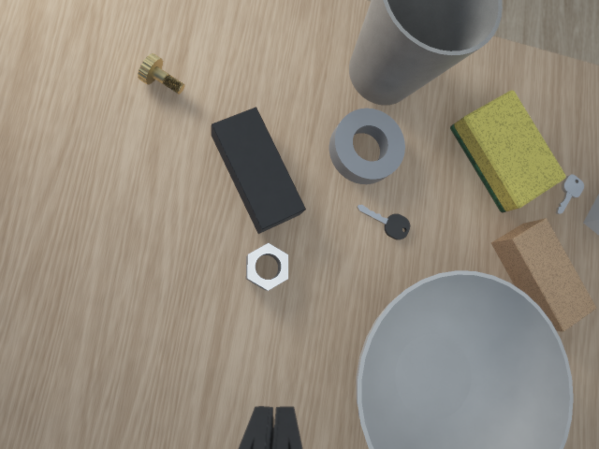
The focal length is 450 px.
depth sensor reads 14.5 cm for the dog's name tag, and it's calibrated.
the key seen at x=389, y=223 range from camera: 39 cm
